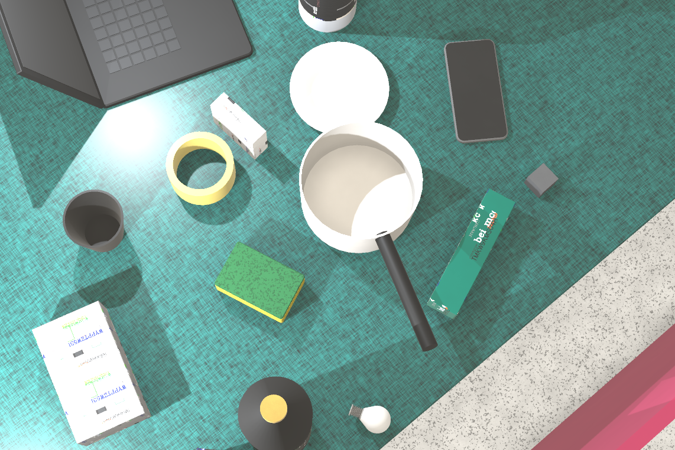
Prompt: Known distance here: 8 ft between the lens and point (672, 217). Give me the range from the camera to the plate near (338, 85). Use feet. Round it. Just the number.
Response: 6

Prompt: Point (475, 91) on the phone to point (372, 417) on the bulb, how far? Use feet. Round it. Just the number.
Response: 2

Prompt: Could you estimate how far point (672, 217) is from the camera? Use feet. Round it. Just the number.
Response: 8

